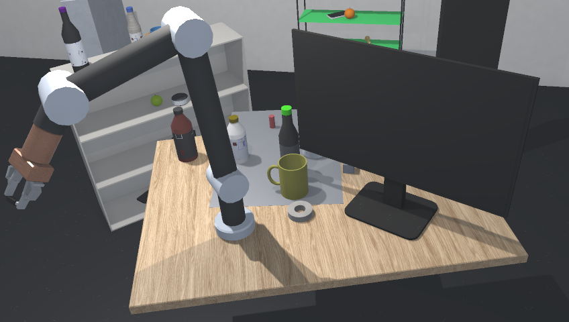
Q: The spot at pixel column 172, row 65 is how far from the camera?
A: 281 cm.
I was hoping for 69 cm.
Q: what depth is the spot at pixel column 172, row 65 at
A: 281 cm.
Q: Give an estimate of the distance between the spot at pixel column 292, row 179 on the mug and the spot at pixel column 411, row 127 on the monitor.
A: 38 cm.
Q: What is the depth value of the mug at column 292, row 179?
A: 149 cm.
